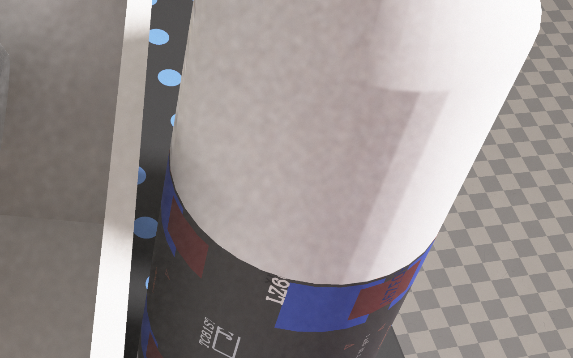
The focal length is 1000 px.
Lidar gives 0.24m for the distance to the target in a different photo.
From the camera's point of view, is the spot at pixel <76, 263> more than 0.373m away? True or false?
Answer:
True.
